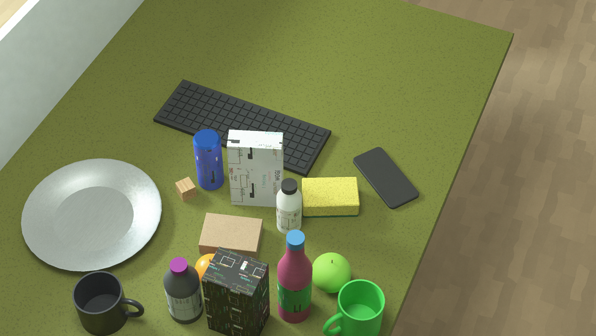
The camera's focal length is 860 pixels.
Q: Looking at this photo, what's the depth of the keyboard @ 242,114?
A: approximately 1.83 m
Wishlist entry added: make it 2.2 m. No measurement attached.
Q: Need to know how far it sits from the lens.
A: approximately 1.83 m
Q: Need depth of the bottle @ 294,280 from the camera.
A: approximately 1.43 m
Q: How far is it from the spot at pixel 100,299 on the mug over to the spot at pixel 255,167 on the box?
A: approximately 0.37 m
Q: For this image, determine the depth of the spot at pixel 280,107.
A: approximately 1.87 m
